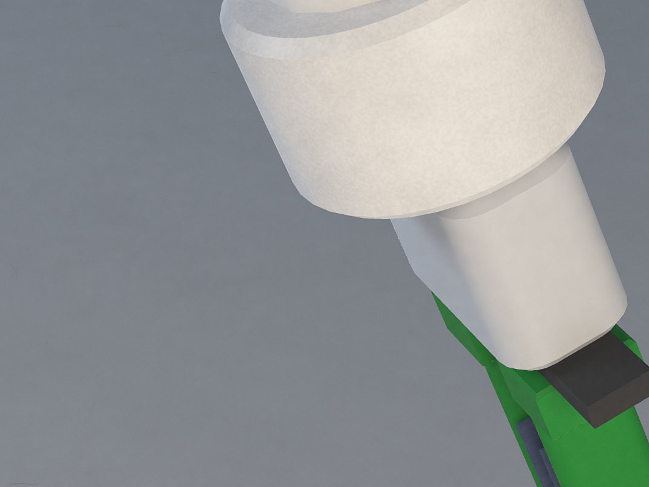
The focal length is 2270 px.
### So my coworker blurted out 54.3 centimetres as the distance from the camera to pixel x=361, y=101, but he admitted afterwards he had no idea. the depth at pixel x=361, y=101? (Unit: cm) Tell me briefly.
Measured from the camera, pixel x=361, y=101 is 44.6 centimetres away.

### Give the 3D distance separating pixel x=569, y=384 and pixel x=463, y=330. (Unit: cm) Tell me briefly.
The straight-line distance between pixel x=569, y=384 and pixel x=463, y=330 is 5.2 centimetres.

